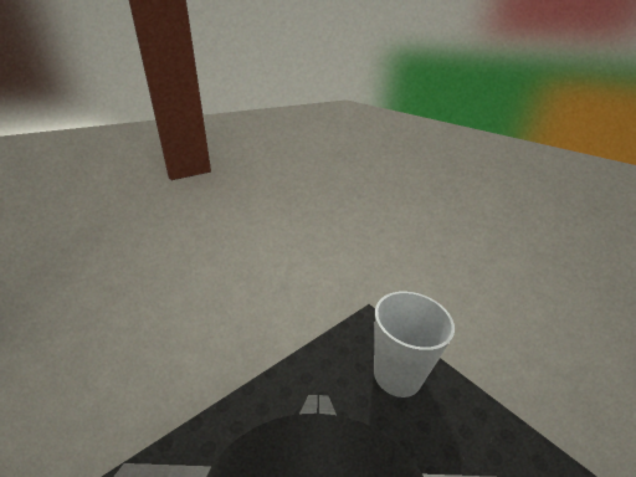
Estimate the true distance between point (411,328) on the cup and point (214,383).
35.3 inches

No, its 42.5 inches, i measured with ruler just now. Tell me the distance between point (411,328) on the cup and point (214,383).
42.5 inches

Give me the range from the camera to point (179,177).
116.9 inches

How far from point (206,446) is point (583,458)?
53.8 inches

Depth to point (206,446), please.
14.5 inches

